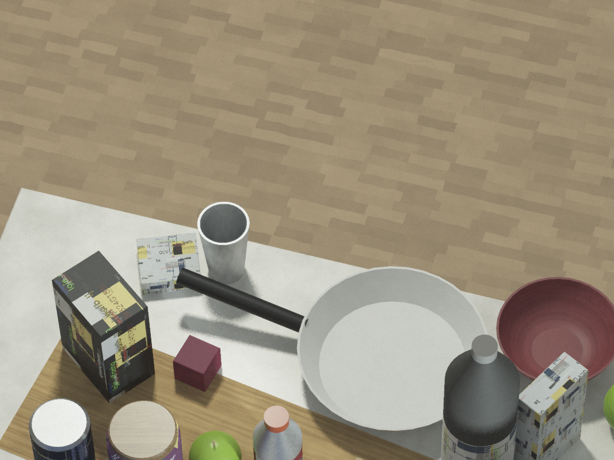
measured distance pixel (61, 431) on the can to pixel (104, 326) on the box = 0.4 ft
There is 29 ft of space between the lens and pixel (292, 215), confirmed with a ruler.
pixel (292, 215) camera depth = 29 ft
